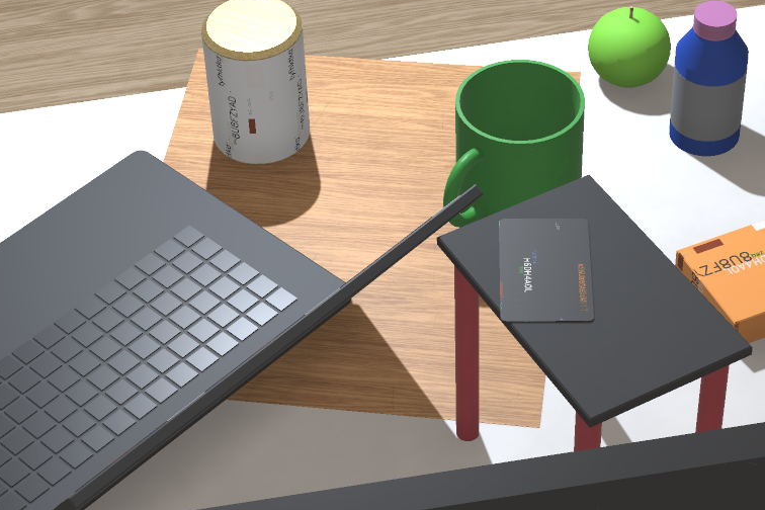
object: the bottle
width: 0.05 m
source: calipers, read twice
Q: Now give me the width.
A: 0.05 m.
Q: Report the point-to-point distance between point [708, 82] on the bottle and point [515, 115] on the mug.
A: ~0.14 m.
